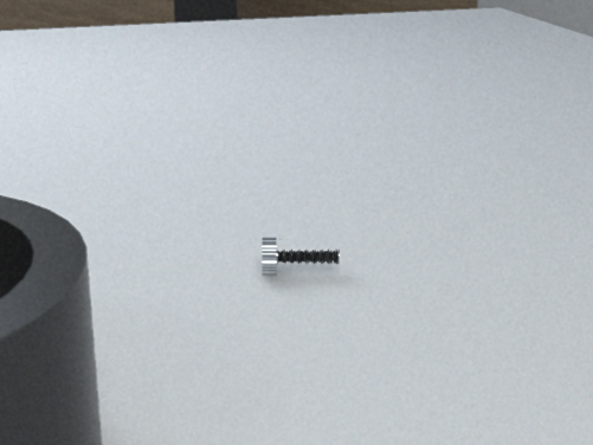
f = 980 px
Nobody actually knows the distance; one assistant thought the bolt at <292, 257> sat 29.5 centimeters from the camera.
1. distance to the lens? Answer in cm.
30.2
